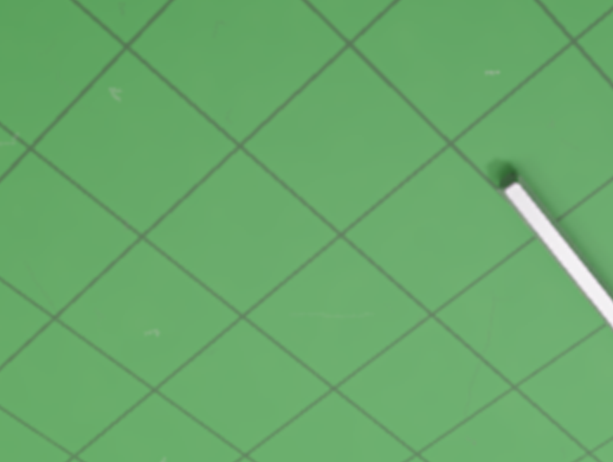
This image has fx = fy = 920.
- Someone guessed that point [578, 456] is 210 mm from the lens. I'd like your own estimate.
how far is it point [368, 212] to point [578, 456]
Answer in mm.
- 75 mm
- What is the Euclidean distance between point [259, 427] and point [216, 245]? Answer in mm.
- 45 mm
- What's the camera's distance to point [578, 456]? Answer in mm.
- 198 mm
